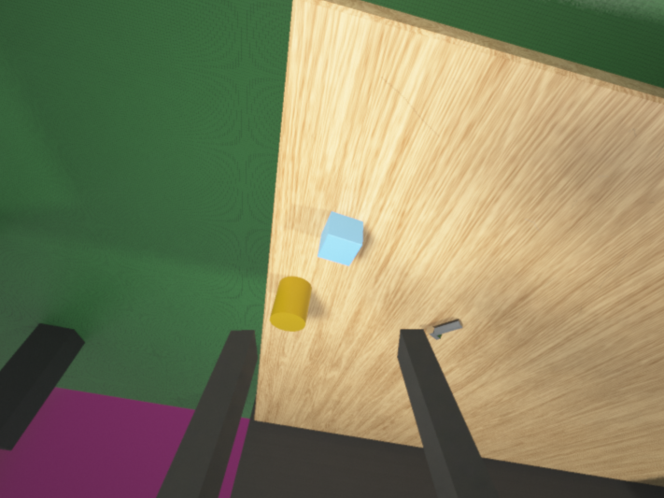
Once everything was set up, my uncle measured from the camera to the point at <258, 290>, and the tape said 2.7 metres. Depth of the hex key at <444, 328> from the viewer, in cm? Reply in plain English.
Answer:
Along the camera's viewing axis, the hex key at <444, 328> is 43.2 cm out.
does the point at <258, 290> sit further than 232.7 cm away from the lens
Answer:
yep
